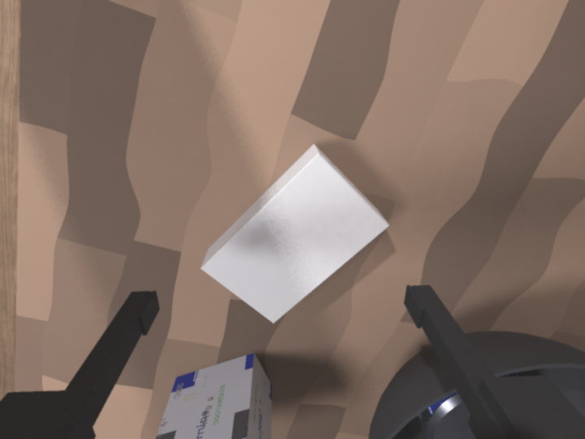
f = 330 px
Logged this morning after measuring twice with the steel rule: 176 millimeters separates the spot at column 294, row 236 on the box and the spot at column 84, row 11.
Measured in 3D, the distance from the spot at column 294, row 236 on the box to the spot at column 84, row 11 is 176 millimeters.
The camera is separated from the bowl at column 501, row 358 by 208 millimeters.
